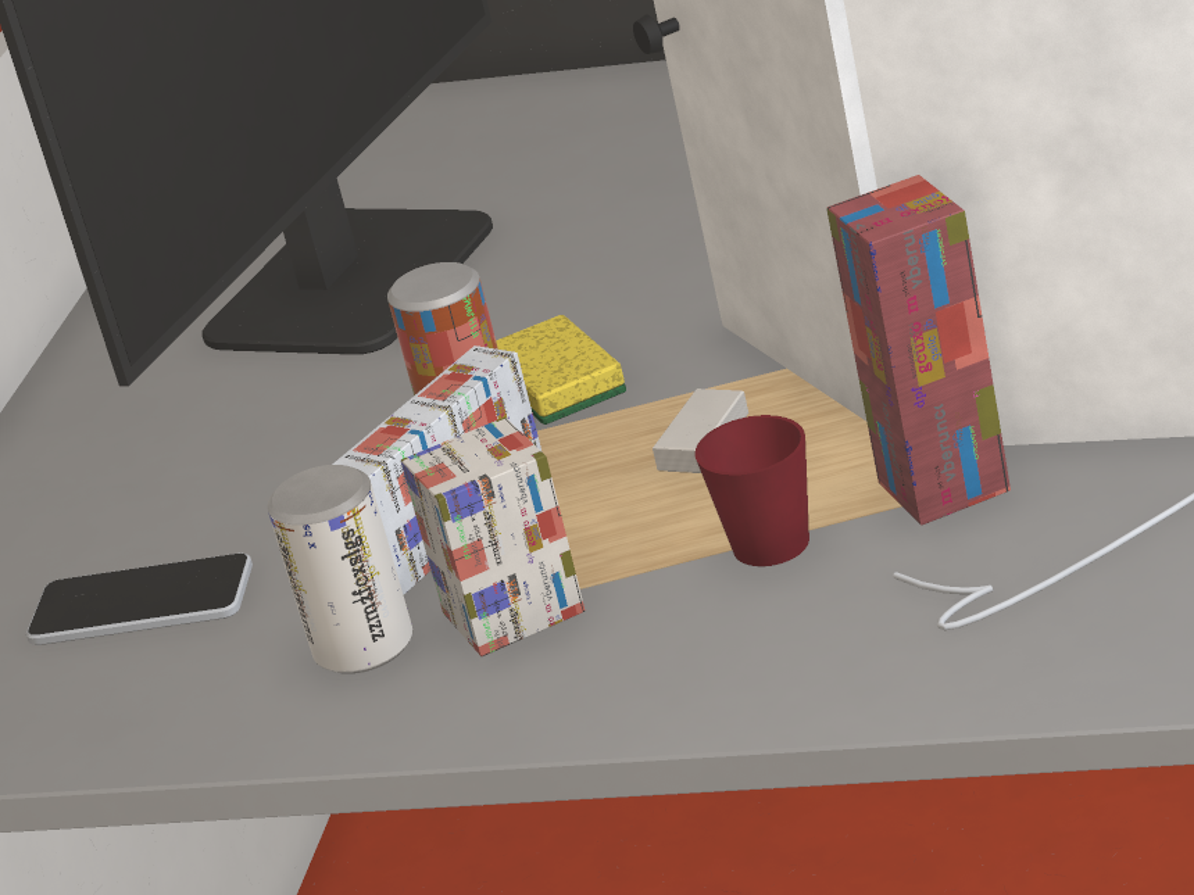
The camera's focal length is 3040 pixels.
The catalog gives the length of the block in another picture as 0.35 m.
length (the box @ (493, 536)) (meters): 0.14
